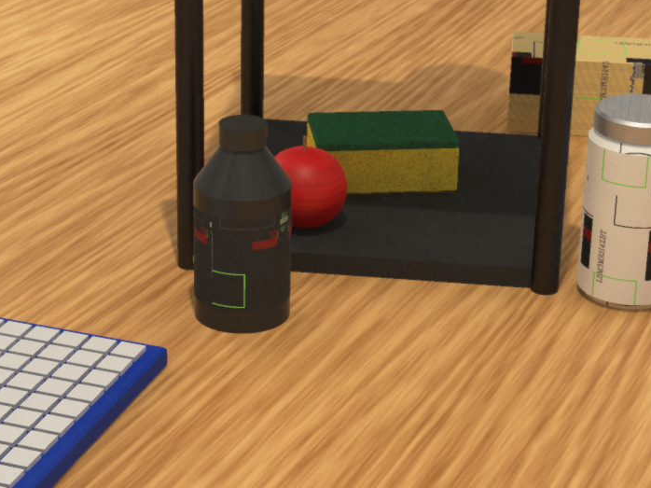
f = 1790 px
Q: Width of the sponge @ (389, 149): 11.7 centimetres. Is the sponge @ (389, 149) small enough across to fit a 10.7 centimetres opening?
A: no
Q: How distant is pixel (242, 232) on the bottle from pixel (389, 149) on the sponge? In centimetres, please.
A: about 28.2 centimetres
